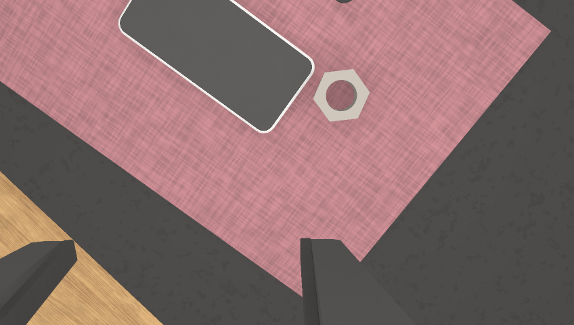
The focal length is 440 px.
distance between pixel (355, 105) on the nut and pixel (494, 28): 12.7 centimetres.
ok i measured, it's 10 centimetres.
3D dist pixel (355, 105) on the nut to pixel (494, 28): 10 centimetres.
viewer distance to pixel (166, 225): 31.1 centimetres.
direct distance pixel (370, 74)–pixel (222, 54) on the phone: 9.6 centimetres.
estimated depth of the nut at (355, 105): 27.3 centimetres.
